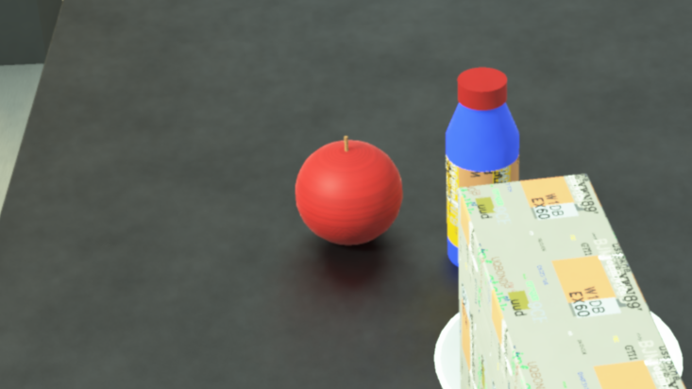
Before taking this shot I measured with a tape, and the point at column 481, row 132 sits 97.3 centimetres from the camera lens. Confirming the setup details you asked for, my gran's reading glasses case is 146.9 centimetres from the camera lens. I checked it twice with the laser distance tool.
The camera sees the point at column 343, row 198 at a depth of 101.6 centimetres.
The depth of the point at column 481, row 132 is 97.3 centimetres.
